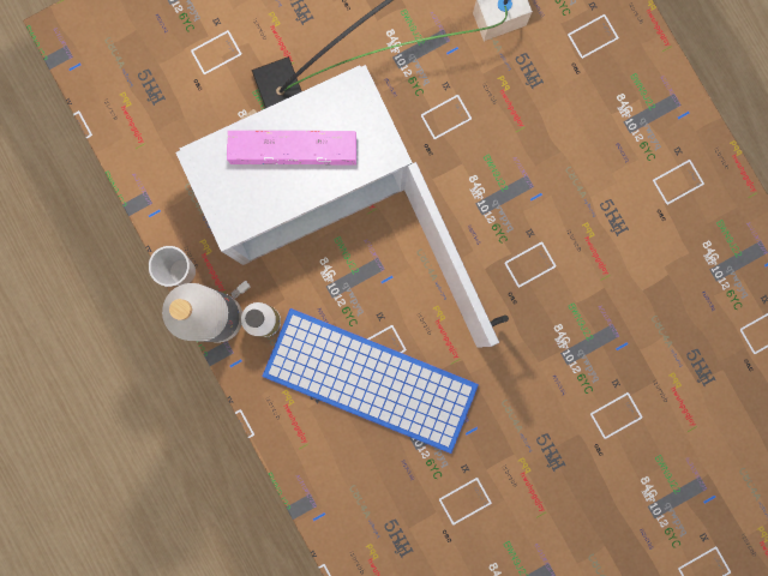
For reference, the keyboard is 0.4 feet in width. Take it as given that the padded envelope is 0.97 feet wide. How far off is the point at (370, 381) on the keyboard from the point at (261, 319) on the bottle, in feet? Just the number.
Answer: 0.8
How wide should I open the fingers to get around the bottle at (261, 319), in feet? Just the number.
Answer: 0.2
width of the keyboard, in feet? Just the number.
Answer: 0.4
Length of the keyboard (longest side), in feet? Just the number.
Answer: 1.1
